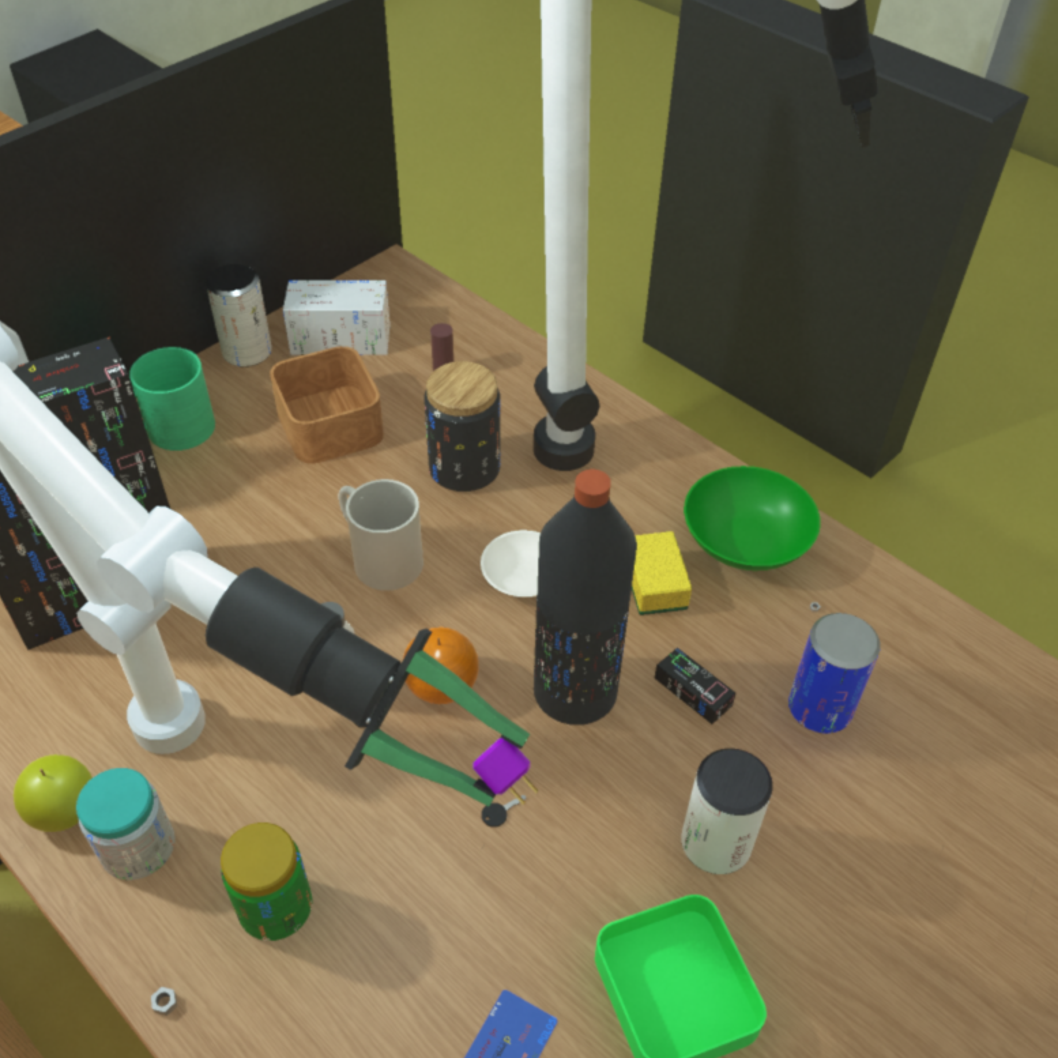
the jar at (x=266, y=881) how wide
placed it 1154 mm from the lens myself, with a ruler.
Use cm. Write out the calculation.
Distance = 115.4 cm, as given
Opposite edges: (228, 896), (303, 866)
Size in pixels = √((303 − 228)² + (896 − 866)²) = 81 px
Focal length ≈ 1180 px
Actual size = distance × size in pixels / focal length = 115.4 × 81 / 1180 = 7.9 cm
